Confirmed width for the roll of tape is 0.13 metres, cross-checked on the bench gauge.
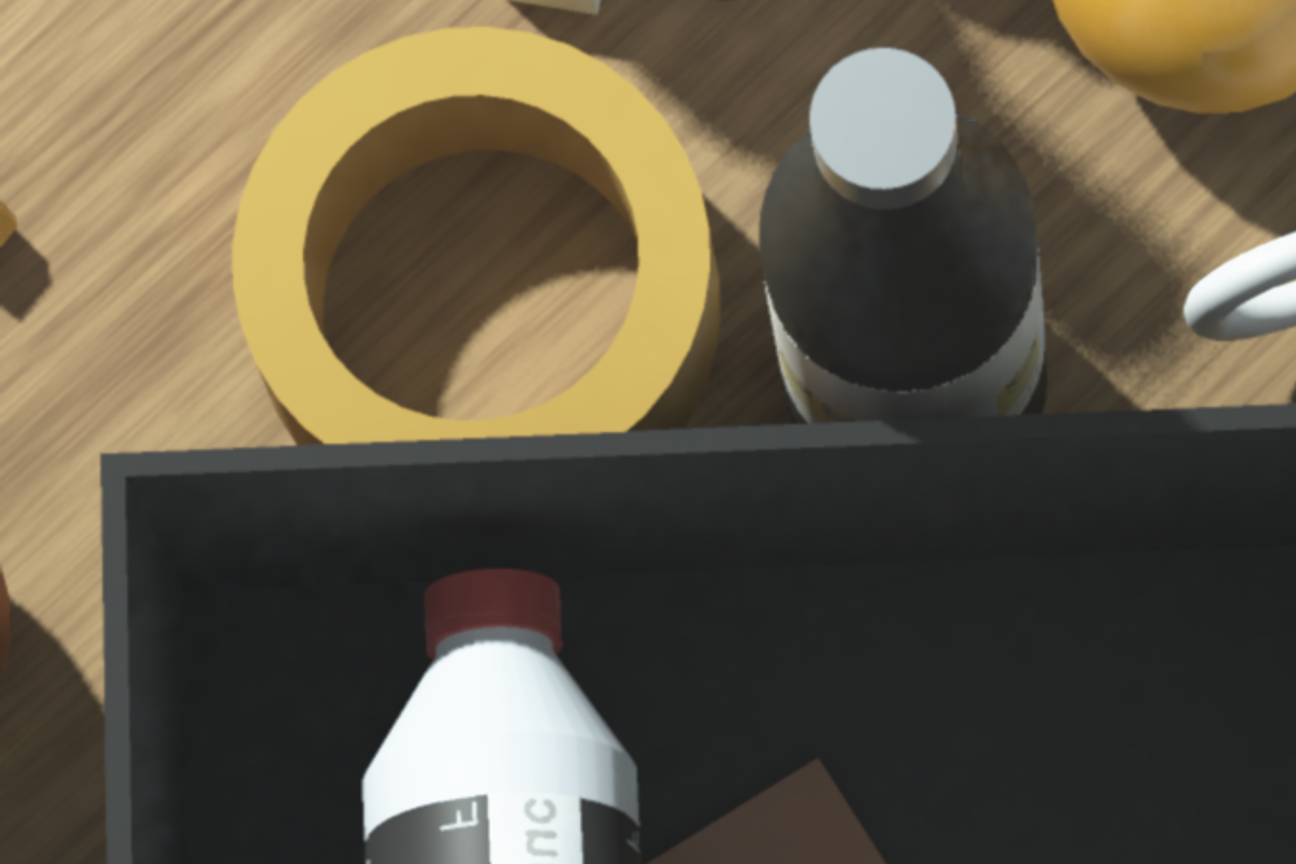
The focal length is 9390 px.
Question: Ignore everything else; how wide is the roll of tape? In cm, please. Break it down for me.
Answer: Physical size = 13.0 cm (as stated)
So the width is 13.0 cm.
